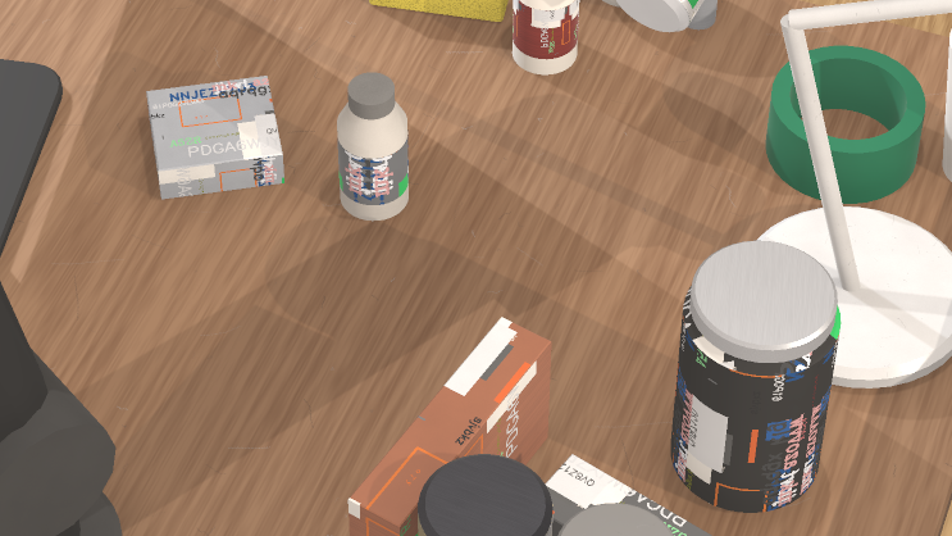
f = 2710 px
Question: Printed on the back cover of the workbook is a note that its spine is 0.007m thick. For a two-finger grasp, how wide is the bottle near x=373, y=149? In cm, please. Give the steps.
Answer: Distance: about 174.5 cm
Edges: (338, 146), (408, 146)
Span in the image = 408 - 338 = 70 px
Real span = distance * span in the image / focal length = 174.5 * 70 / 2710 = 4.5 cm
